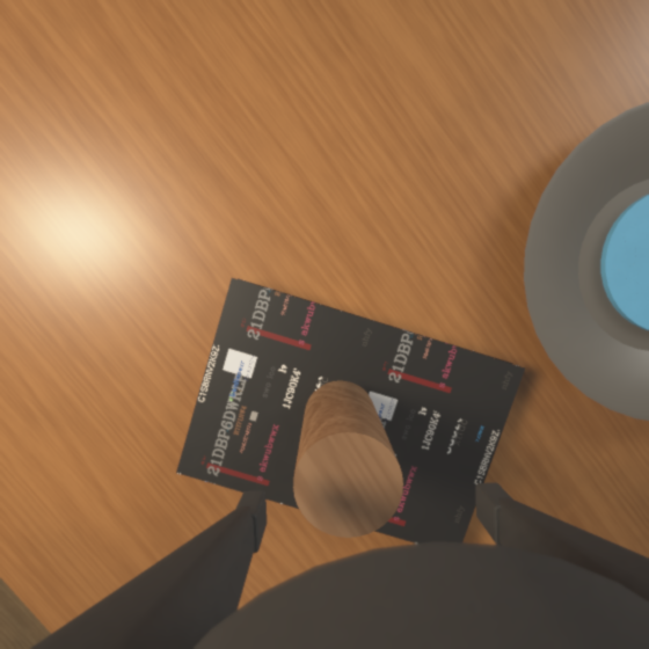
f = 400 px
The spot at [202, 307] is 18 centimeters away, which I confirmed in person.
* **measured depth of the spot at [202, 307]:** 18 centimeters
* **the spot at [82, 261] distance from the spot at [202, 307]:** 6 centimeters
